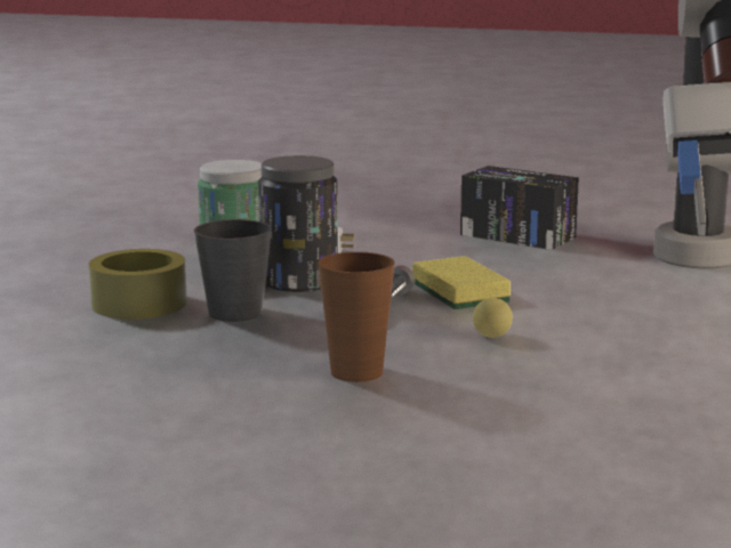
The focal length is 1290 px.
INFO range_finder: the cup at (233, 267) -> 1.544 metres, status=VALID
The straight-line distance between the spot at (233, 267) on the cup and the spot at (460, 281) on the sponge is 0.293 metres.
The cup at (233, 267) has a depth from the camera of 1.544 metres.
